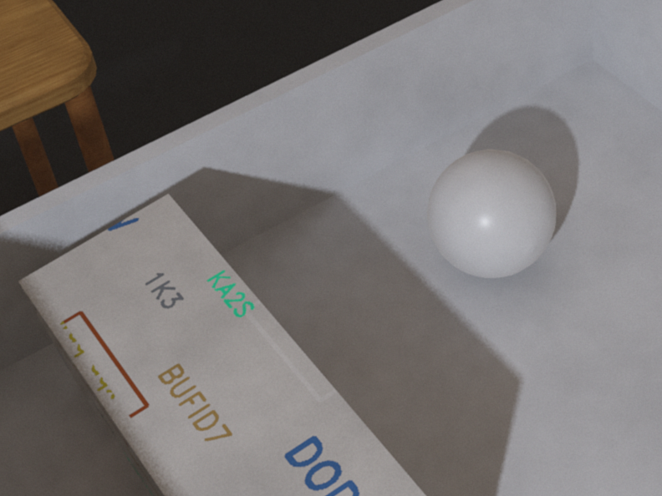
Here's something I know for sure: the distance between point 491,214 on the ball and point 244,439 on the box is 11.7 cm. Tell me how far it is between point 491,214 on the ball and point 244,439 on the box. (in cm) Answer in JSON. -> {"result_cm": 11.7}
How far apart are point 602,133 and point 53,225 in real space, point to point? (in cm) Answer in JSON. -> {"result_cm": 19.4}
